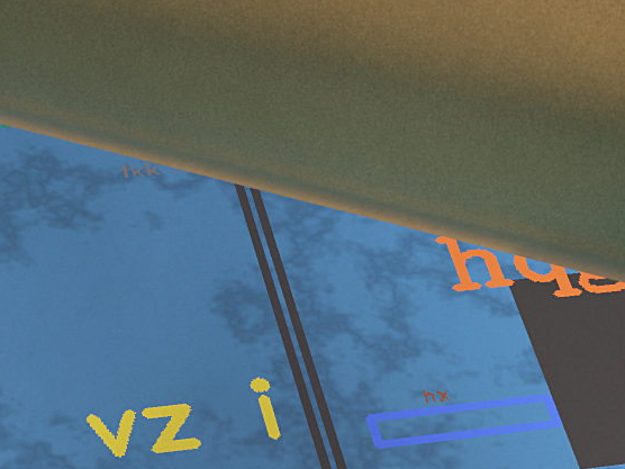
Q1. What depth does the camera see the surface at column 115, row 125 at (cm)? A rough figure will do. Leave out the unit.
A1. 46

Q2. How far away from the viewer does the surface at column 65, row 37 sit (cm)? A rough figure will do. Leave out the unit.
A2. 45

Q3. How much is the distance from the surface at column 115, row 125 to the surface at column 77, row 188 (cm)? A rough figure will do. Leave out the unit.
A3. 39

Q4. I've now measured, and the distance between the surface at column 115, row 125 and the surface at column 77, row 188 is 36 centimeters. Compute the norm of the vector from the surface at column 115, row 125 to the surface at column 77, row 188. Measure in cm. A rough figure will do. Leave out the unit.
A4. 36

